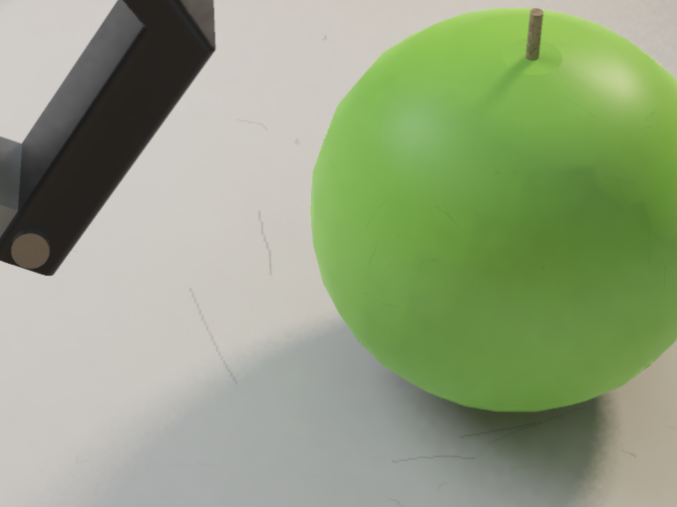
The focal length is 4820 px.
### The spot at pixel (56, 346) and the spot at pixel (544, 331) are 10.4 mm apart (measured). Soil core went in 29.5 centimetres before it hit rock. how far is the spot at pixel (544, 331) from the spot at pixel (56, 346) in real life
I think there's been a mix-up: it looks like 10.4 centimetres, not 10.4 mm.

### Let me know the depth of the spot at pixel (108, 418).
approximately 91.6 centimetres

